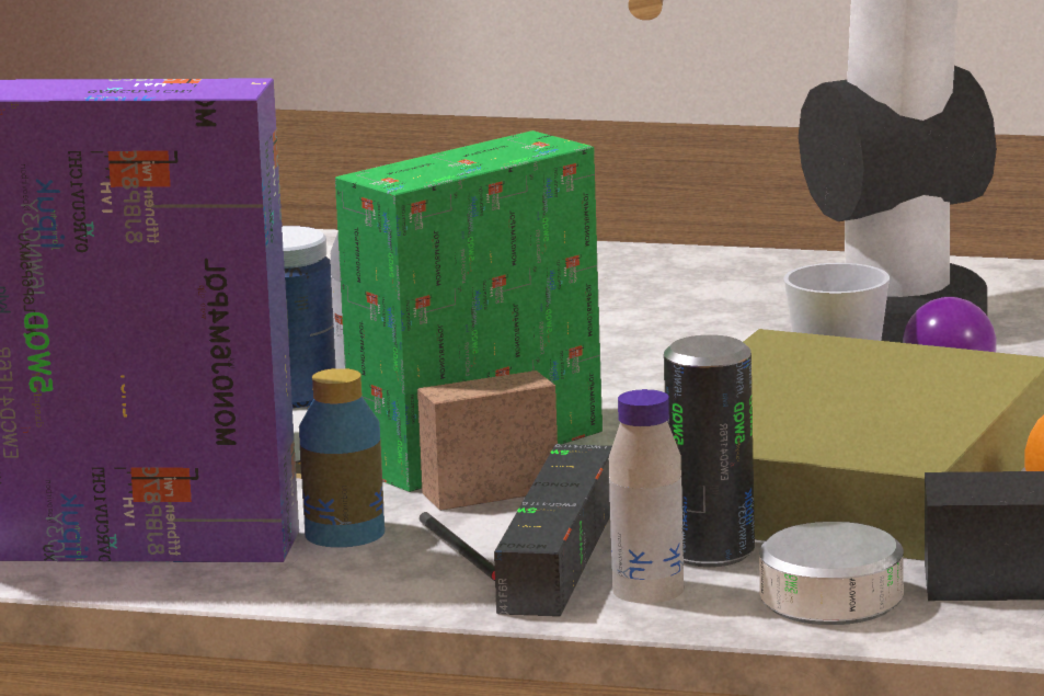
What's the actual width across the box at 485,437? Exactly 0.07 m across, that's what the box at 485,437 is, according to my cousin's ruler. The box at 485,437 has a width of 0.07 m.
